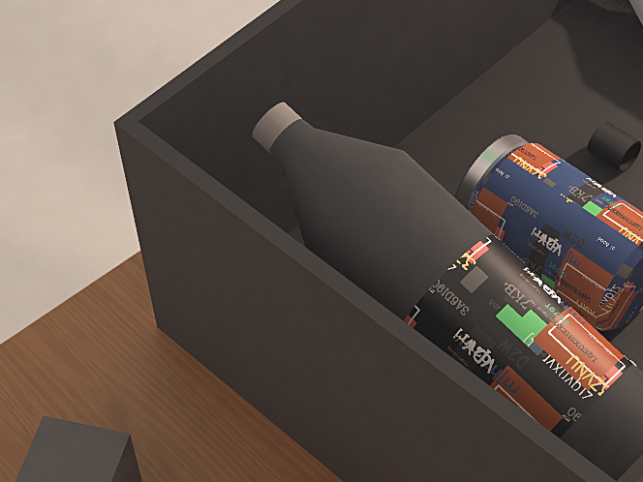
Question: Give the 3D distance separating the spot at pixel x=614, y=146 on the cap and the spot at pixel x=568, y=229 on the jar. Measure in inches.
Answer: 5.6 in

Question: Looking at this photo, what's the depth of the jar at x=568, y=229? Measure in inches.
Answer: 44.6 in

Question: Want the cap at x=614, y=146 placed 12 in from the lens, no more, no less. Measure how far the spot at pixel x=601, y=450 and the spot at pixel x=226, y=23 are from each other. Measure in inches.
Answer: 69.2 in

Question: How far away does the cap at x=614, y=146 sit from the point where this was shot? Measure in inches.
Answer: 49.1 in

